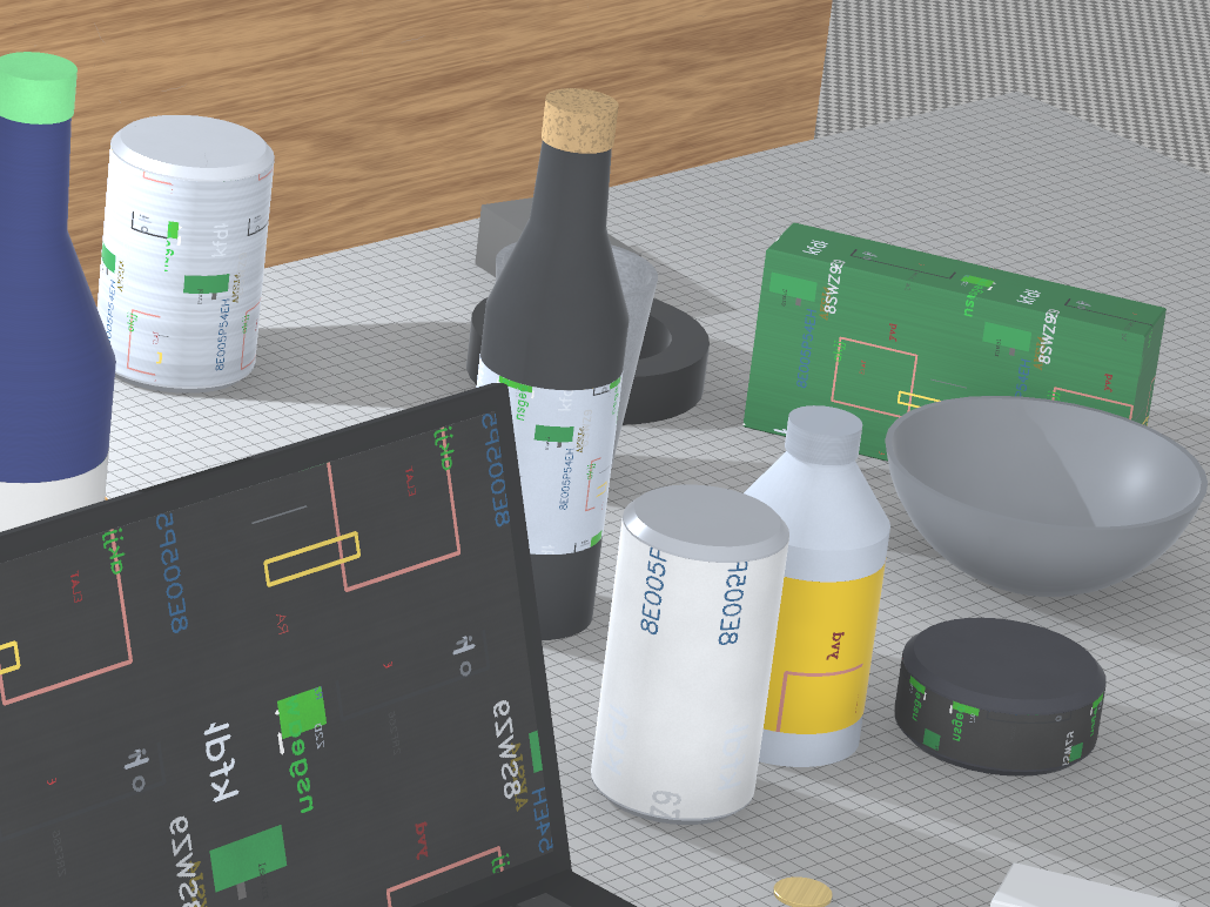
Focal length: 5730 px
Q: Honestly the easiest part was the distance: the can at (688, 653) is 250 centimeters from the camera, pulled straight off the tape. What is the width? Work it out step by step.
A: Distance from the camera ≈ 250.0 cm (from the question)
Edges: (606, 644), (770, 665)
Size in pixels = √((770 - 606)² + (665 - 644)²) = 165 px
Physical size = distance from the camera · size in pixels / focal length = 250.0 · 165 / 5730 = 7.2 cm
